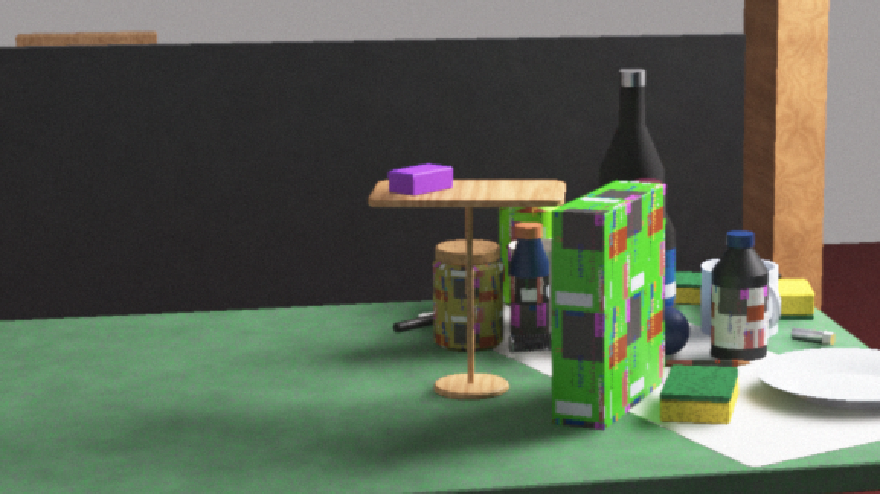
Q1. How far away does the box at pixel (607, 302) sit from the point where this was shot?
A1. 181 cm

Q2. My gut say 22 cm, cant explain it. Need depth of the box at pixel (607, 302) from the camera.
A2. 181 cm

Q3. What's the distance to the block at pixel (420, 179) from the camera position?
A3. 189 cm

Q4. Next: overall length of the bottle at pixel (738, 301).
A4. 14 cm

